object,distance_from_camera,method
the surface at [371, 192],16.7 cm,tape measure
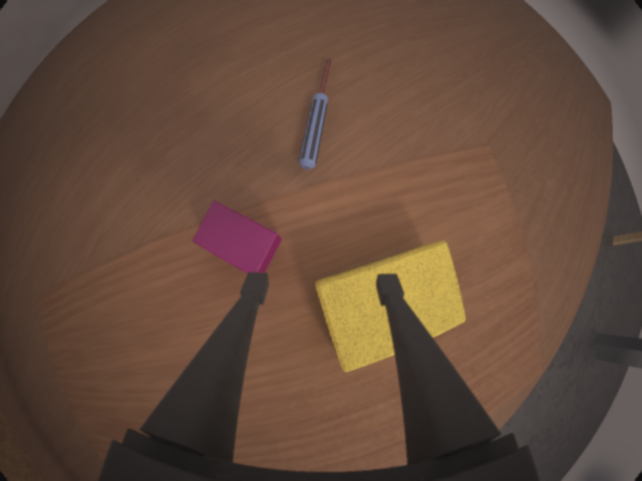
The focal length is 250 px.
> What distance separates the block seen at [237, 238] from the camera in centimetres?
13 cm.
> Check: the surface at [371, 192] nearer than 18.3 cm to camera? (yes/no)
yes
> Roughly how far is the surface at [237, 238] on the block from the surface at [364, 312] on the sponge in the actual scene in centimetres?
It comes to 8 cm.
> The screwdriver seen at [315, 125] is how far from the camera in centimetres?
Depth: 16 cm.
